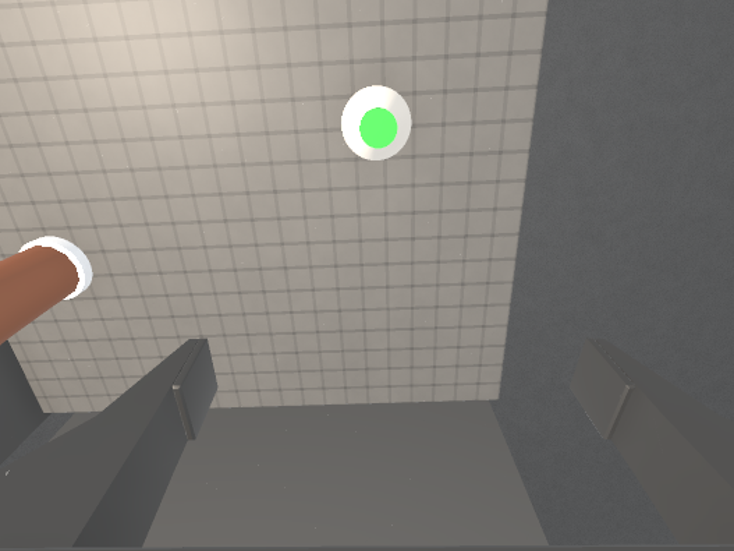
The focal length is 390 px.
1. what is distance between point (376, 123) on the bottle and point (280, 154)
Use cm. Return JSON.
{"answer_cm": 22}
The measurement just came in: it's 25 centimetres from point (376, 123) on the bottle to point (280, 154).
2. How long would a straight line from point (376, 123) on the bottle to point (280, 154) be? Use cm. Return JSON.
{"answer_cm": 25}
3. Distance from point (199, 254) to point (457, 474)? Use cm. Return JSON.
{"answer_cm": 57.4}
